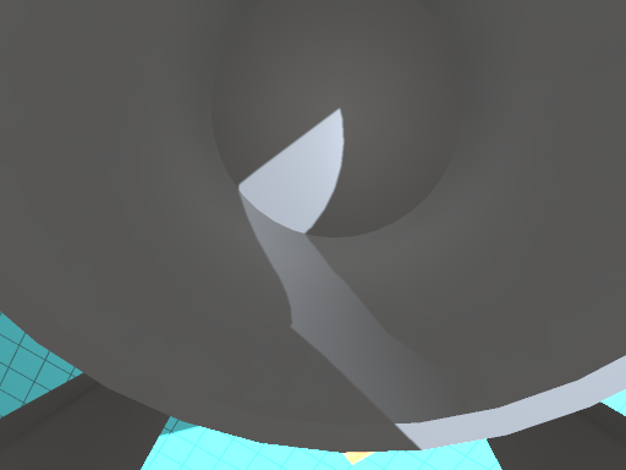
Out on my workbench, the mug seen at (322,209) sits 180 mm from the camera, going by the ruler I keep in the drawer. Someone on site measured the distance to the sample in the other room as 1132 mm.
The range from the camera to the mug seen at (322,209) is 180 mm.
